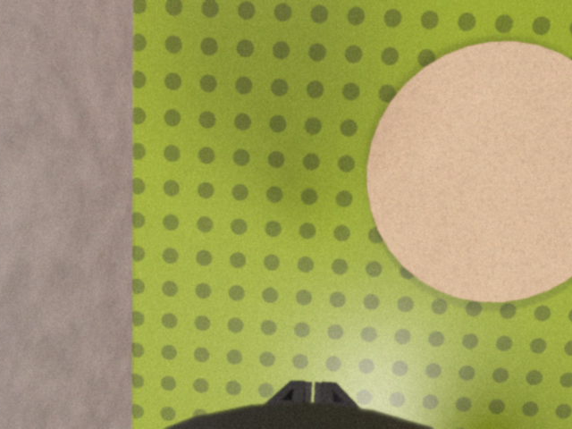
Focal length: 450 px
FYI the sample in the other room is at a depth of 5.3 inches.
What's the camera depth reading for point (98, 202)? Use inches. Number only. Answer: 33.2
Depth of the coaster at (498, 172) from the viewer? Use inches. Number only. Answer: 6.8
